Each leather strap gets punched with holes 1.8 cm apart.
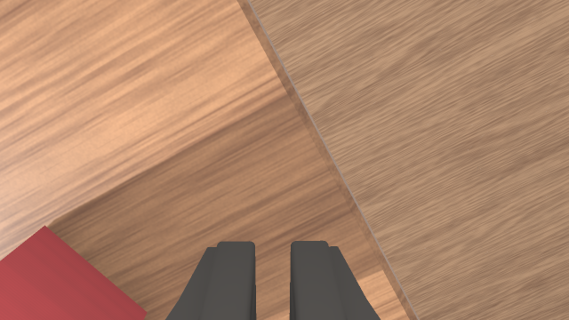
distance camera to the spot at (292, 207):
10.5 cm
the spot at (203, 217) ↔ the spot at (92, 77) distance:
4.3 cm
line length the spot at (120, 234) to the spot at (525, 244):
104.8 cm
